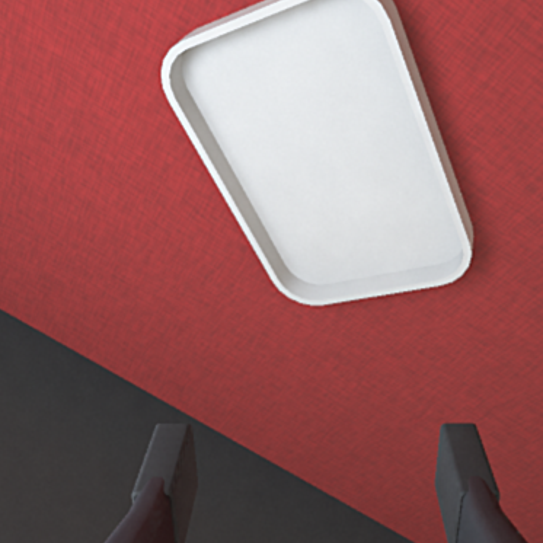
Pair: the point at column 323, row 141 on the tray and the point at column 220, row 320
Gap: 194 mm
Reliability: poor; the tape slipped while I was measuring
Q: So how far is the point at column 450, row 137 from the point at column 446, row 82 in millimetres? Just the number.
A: 34
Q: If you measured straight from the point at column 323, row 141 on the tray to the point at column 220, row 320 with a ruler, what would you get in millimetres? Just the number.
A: 198
